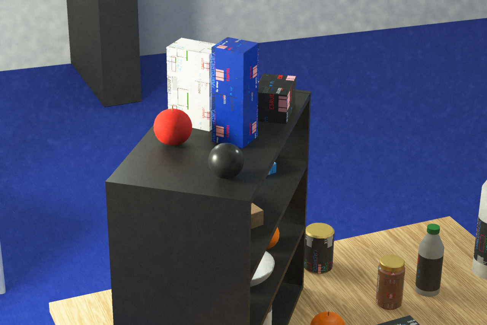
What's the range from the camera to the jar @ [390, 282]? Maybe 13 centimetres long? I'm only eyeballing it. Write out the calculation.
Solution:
Actual size ≈ 13.1 cm
Endpoints: (388, 309), (392, 254)
Size in the image = √((392 − 388)² + (309 − 254)²) = 55 px
Focal length ≈ 1060 px
Distance = focal length × actual size / size in the image = 1060 × 13.1 / 55 = 252.5 cm
